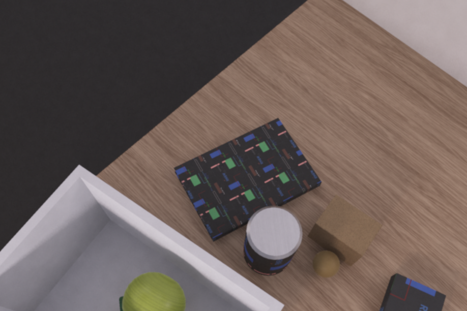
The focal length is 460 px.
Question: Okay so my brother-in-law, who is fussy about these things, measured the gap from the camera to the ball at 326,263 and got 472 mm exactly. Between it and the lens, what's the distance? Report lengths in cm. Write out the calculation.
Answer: Distance from the camera = 47.2 cm (your figure)
No estimate is needed, so the answer is 47.2 cm.
